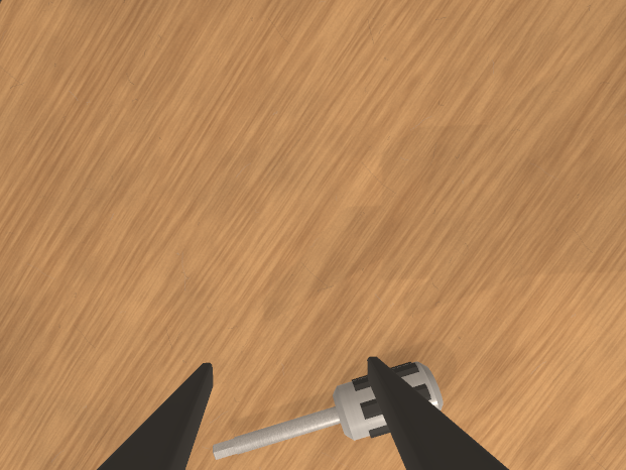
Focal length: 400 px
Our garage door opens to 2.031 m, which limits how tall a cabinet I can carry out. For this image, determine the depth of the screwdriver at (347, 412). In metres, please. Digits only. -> 0.167
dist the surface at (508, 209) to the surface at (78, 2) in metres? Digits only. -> 0.207
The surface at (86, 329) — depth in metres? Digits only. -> 0.178
